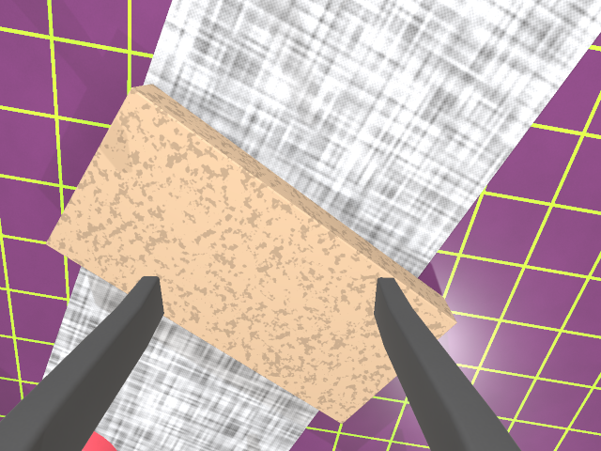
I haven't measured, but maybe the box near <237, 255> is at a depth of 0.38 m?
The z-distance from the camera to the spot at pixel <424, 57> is 0.213 m.
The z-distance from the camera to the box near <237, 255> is 0.229 m.
